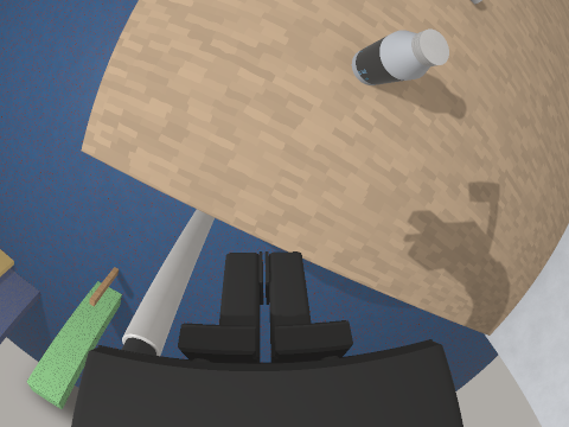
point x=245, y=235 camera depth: 138 cm
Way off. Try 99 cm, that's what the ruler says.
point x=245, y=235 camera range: 99 cm
